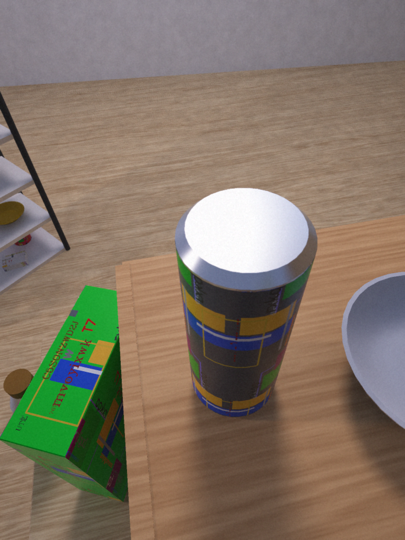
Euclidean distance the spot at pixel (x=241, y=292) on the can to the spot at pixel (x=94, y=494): 45cm
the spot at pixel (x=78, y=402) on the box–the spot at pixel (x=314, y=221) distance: 153cm
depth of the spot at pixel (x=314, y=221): 166cm
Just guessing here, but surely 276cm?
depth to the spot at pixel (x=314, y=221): 166cm
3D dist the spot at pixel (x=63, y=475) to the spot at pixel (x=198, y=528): 25cm
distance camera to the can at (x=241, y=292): 12cm
